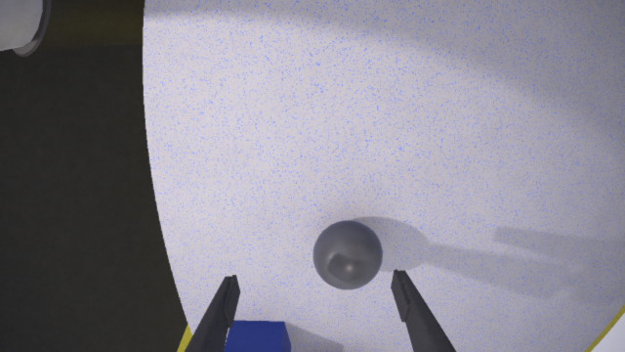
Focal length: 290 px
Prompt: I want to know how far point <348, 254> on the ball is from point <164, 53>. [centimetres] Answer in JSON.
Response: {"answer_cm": 20.5}

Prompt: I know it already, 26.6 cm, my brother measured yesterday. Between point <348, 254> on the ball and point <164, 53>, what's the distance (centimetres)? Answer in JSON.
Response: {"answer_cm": 26.6}

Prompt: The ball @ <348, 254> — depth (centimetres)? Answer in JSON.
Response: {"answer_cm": 25.7}

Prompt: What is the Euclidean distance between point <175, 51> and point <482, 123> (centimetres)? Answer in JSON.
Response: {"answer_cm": 32.4}

